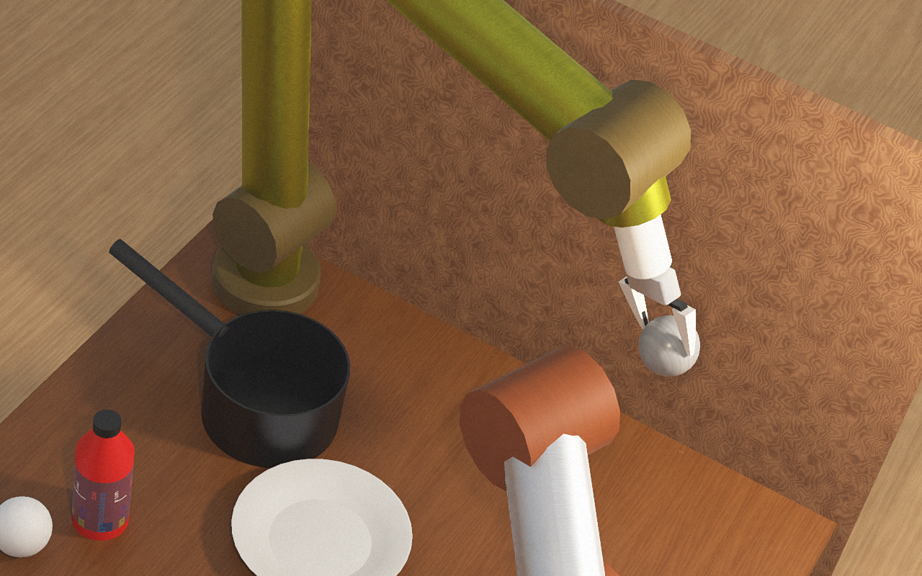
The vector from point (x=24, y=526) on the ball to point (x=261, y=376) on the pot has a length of 1.3 ft.
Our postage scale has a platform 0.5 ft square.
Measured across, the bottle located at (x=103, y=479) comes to 0.2 ft.
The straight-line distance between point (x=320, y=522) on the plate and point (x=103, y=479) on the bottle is 0.9 ft.
